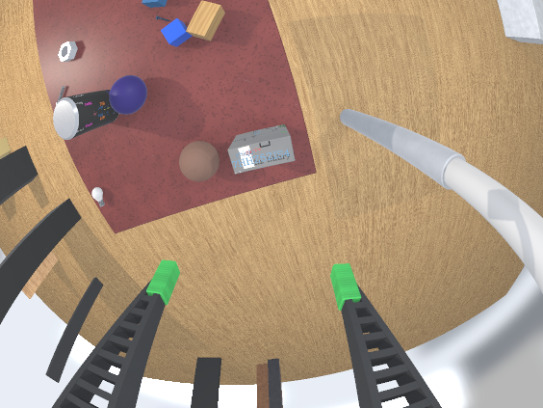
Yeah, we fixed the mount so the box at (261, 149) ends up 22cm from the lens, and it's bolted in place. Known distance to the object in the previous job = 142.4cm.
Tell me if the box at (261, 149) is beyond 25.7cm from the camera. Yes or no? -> No
